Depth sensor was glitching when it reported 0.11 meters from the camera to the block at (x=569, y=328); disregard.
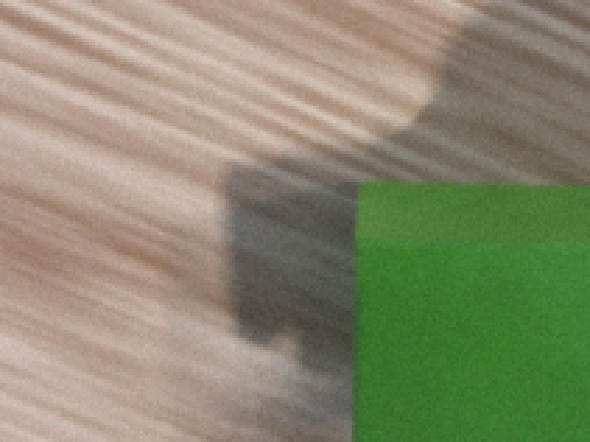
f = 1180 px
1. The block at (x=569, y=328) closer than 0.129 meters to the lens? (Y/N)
N
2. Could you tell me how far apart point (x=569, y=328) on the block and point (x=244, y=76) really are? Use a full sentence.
As the crow flies, point (x=569, y=328) on the block to point (x=244, y=76) is 0.076 meters.
